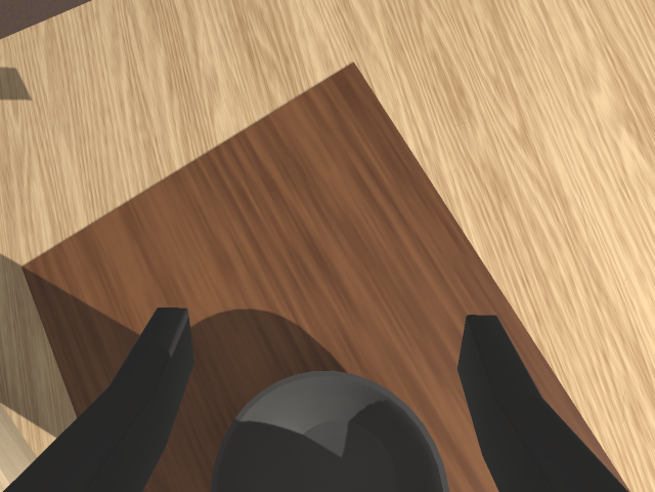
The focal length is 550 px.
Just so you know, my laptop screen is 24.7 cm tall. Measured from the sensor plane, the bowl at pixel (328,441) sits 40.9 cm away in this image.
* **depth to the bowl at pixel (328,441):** 40.9 cm
